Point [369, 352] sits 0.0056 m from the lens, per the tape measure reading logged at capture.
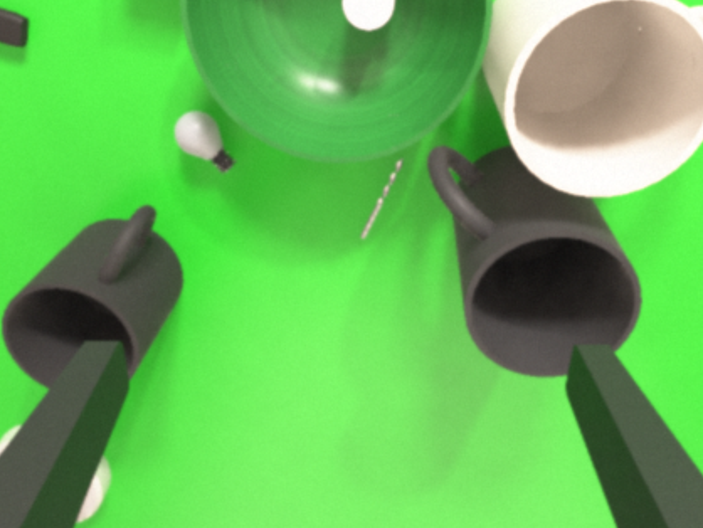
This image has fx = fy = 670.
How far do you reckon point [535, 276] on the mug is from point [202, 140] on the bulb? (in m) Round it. approx. 0.21 m
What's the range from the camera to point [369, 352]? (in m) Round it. That 0.0056 m doesn't fit this picture. I'd estimate 0.46 m.
